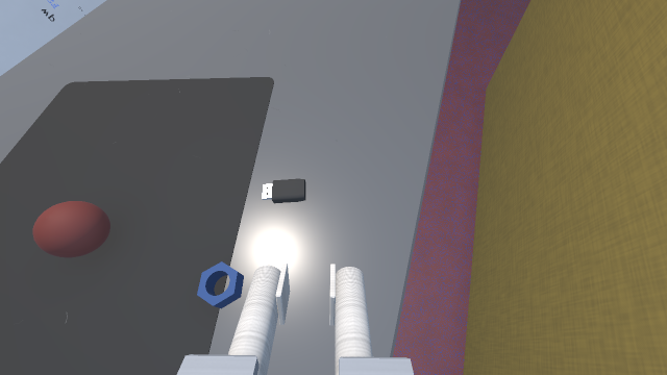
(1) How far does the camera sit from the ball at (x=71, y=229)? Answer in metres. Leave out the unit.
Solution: 0.19
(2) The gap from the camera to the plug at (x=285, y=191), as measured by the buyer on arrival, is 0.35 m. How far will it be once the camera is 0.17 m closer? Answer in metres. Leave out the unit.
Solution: 0.18
